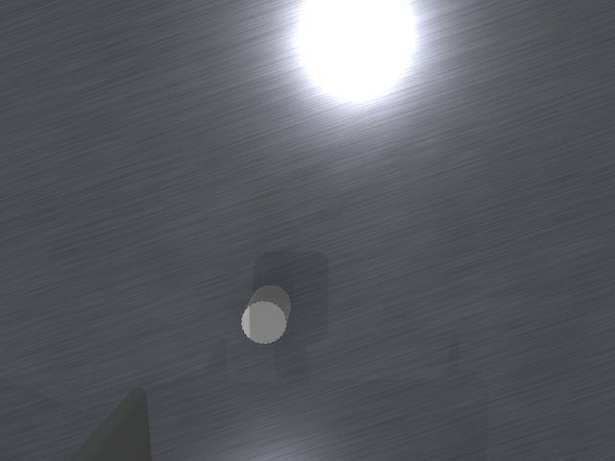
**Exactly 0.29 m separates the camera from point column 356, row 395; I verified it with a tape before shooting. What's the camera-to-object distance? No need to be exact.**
0.29 m

